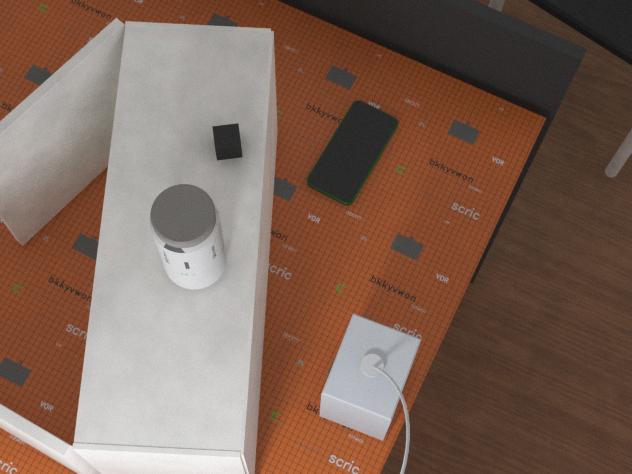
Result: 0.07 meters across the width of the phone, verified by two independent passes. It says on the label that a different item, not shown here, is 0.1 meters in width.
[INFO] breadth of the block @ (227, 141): 0.03 meters
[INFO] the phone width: 0.07 meters
